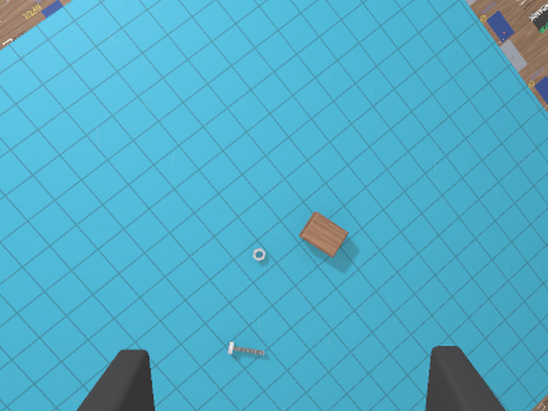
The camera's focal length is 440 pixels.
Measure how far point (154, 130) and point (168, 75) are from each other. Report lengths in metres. about 0.048m
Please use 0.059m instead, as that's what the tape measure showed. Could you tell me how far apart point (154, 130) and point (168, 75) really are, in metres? 0.059m
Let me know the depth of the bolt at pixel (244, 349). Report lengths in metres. about 0.458m
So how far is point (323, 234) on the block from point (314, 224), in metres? about 0.013m
